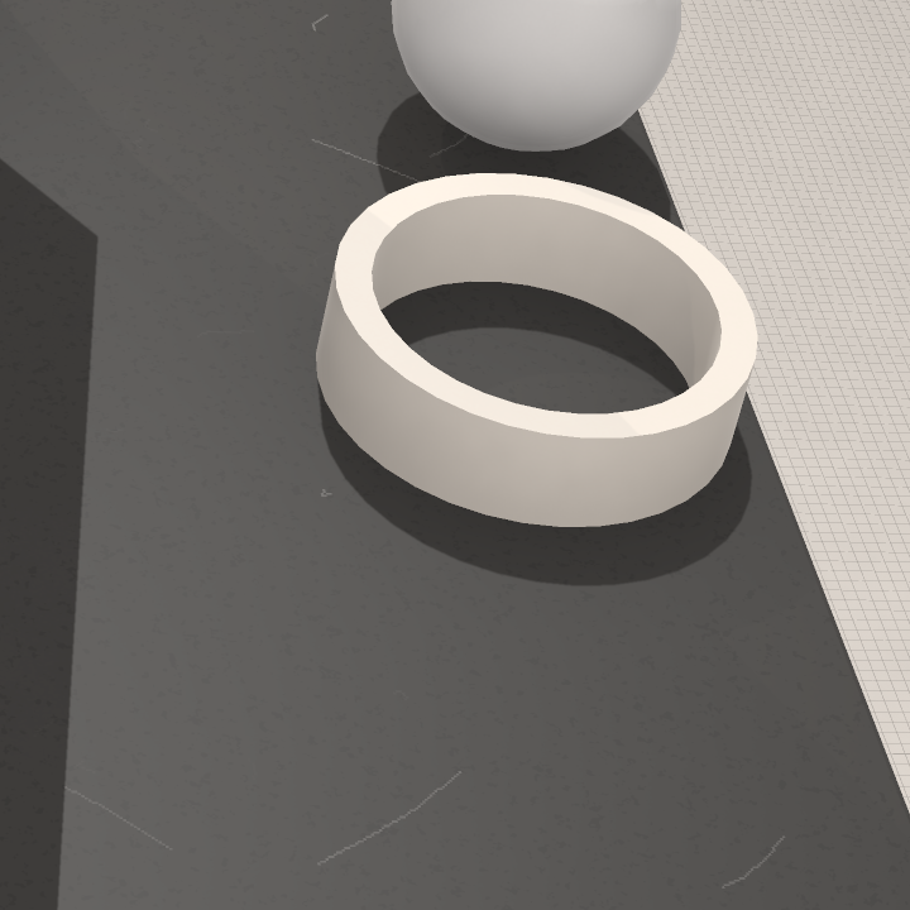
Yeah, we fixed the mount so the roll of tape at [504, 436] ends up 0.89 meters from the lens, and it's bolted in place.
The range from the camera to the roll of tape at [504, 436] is 0.89 meters.
